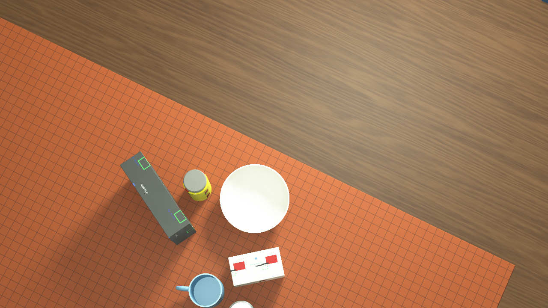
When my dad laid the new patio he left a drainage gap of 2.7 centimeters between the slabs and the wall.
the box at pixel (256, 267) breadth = 7 centimeters
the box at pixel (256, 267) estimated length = 12 centimeters
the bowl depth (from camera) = 211 centimeters
